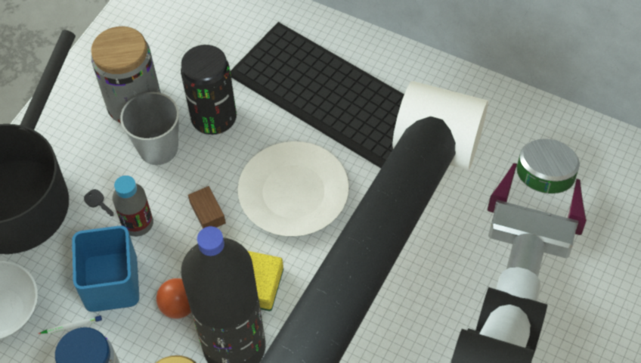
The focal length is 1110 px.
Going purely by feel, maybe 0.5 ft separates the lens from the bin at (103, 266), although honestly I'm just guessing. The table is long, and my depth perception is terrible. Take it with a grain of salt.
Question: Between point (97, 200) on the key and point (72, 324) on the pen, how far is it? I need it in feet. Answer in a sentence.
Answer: The direct distance between point (72, 324) on the pen and point (97, 200) on the key works out to 0.7 ft.

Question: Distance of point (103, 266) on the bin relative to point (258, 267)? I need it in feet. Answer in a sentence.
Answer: From point (103, 266) on the bin to point (258, 267) it is 0.8 ft.

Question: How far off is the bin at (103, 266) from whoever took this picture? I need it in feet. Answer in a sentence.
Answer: The camera is separated from the bin at (103, 266) by 5.3 ft.

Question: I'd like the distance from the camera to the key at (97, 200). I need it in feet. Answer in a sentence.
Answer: Relative to the camera, the key at (97, 200) sits at a depth of 5.5 ft.

